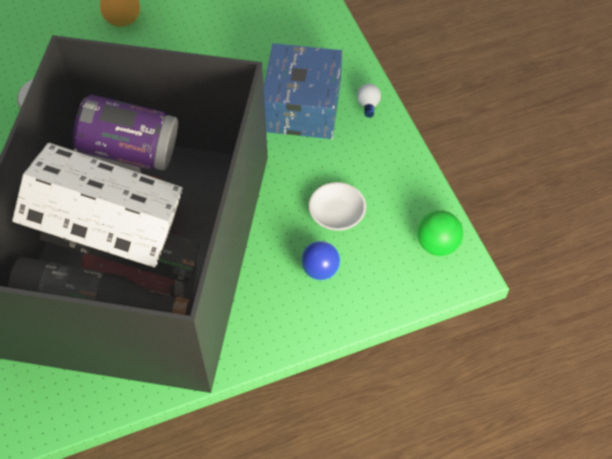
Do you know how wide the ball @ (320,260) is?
0.05 metres.
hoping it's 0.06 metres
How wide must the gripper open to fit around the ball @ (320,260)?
0.05 metres.
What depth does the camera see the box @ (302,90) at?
1.41 metres.
